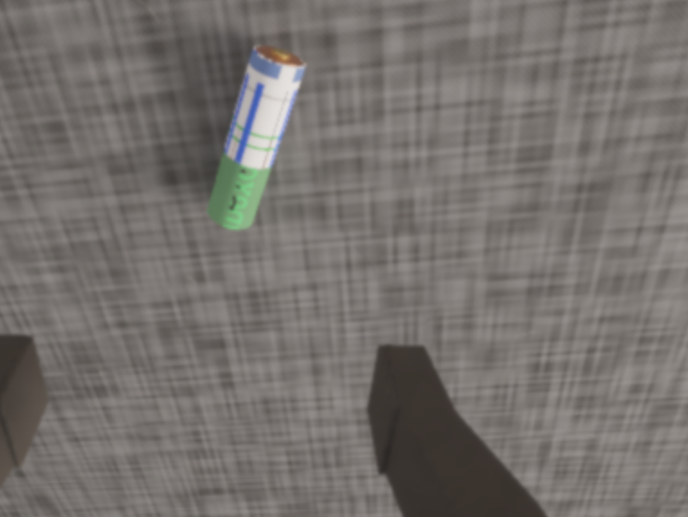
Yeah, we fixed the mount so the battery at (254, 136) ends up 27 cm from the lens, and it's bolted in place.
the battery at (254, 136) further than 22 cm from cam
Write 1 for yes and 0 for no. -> 1
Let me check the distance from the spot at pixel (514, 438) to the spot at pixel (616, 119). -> 23 cm
